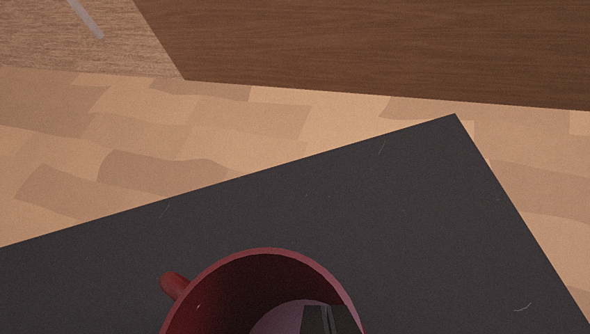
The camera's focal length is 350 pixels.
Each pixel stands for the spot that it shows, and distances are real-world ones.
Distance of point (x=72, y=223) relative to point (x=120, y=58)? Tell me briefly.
211.7 centimeters or so.
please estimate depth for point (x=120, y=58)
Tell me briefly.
I'd say 212.2 centimeters.
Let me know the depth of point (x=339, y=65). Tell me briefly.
I'd say 68.9 centimeters.
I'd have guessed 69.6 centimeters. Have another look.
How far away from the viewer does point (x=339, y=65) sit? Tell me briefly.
Approximately 68.9 centimeters.
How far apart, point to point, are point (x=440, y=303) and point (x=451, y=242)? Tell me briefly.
About 4.1 centimeters apart.
